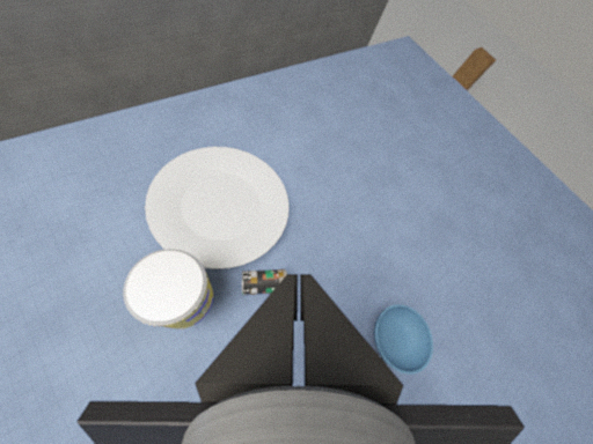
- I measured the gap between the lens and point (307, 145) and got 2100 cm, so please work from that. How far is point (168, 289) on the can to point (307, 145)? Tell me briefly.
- roughly 36.8 cm
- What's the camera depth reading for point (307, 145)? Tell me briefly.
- It looks closer to 50.5 cm, so I'd double-check that 2100 cm.
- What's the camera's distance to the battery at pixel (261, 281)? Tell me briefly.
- Roughly 34.4 cm.
